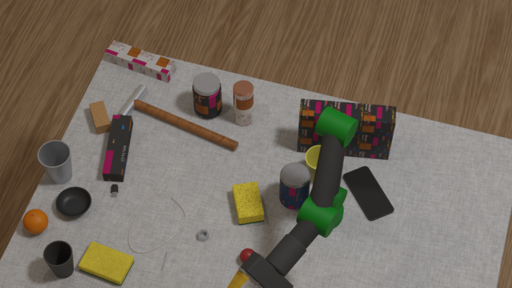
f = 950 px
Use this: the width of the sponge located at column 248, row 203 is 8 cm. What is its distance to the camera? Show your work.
True size = 8.0 cm (given)
Edges: (235, 205), (261, 200)
Size in pixels = √((261 − 235)² + (205 − 200)²) = 26 px
Distance from the camera = focal length × true size ÷ size in pixels = 950 × 8.0 ÷ 26 = 292.3 cm
